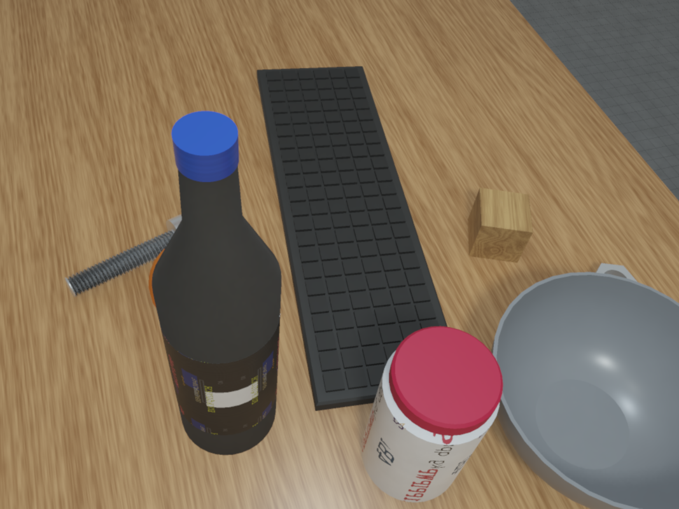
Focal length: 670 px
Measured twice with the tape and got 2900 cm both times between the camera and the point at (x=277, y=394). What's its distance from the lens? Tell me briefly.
2900 cm can't be right. It looks like about 55.6 cm.
